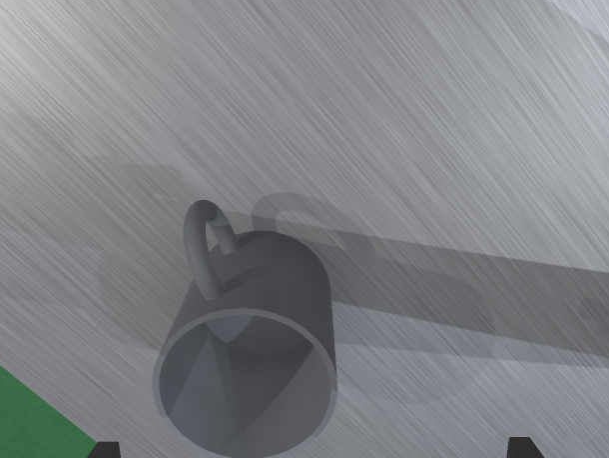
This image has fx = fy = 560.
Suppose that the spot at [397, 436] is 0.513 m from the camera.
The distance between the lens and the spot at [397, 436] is 0.513 m.
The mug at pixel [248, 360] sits 0.465 m from the camera.
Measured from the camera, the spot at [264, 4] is 0.383 m away.
